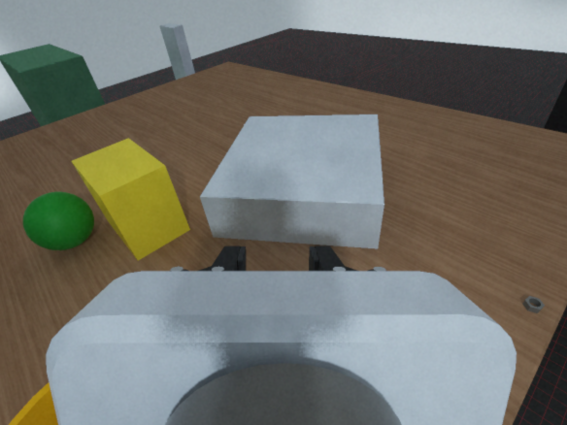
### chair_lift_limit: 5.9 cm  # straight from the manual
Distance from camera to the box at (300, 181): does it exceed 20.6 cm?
yes

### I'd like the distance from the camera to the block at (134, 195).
about 26.2 cm

